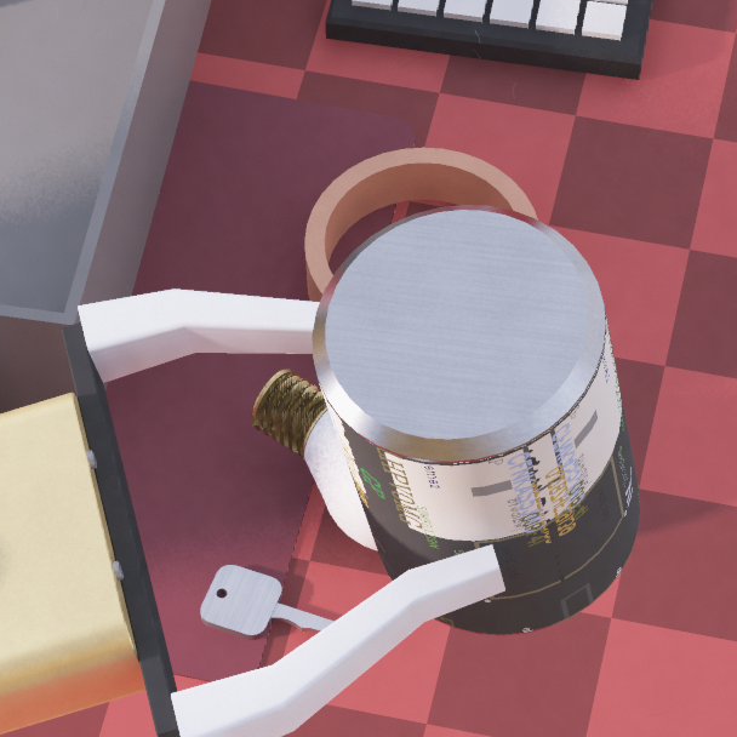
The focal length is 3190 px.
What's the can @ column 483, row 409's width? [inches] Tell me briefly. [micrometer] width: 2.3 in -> 2.3 in
